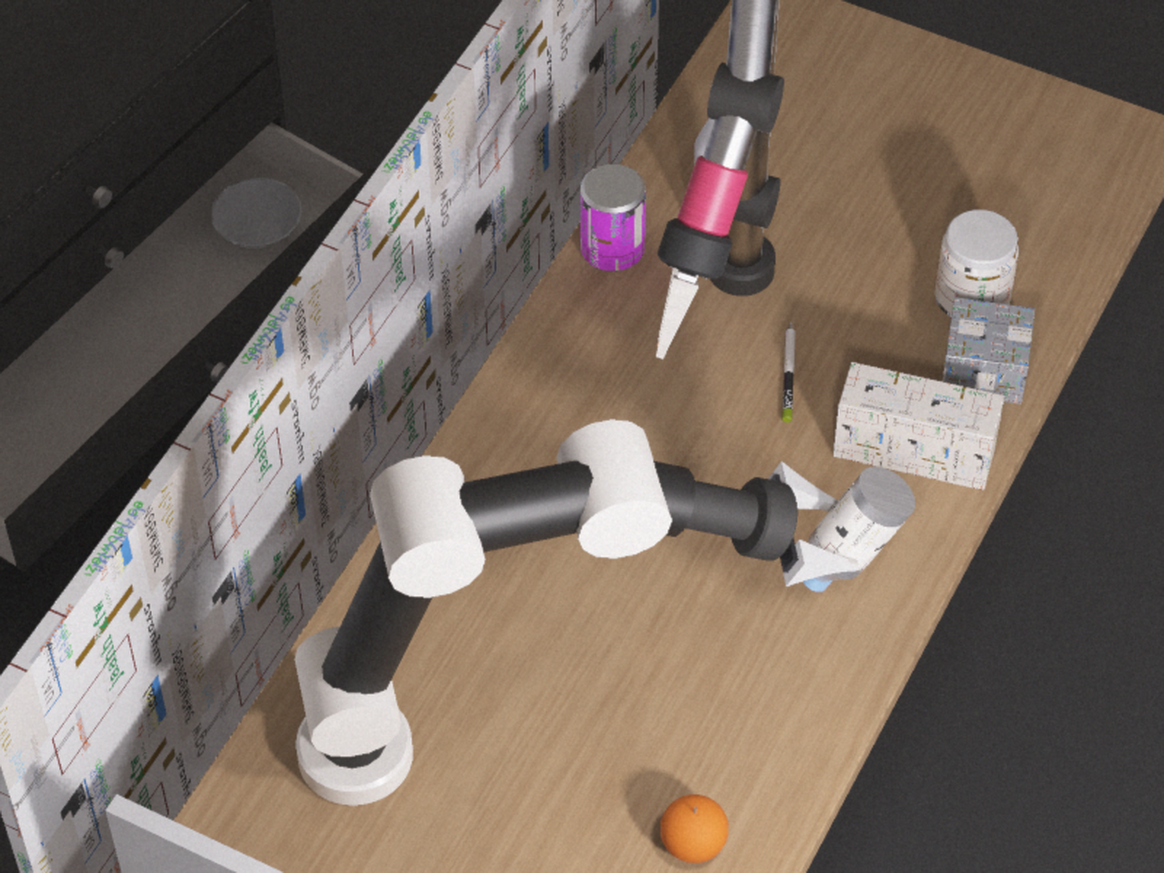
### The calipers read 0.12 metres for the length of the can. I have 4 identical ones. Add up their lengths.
That would be 0.48 metres.

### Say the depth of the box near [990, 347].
The camera is 3.18 metres from the box near [990, 347].

